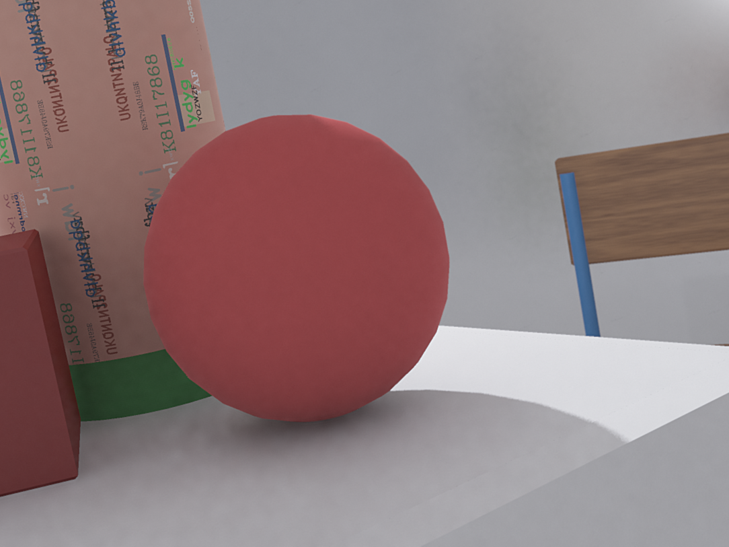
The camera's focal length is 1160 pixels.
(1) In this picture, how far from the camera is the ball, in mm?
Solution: 220 mm
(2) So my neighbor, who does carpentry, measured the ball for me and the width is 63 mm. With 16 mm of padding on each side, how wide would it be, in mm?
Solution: 95 mm
